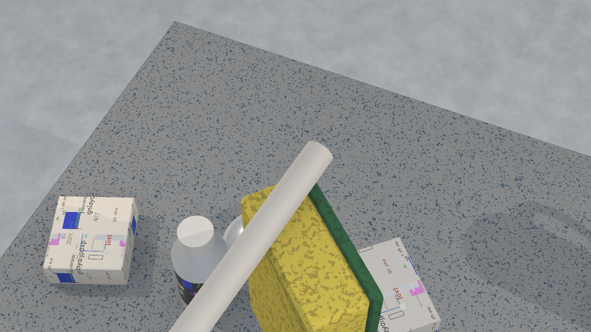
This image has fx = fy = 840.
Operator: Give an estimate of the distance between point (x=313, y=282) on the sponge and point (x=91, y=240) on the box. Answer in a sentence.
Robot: The distance from point (x=313, y=282) on the sponge to point (x=91, y=240) on the box is 468 millimetres.
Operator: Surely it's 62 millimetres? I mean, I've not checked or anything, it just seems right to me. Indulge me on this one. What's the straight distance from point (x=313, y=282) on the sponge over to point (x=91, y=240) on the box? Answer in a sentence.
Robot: As the crow flies, point (x=313, y=282) on the sponge to point (x=91, y=240) on the box is 468 millimetres.
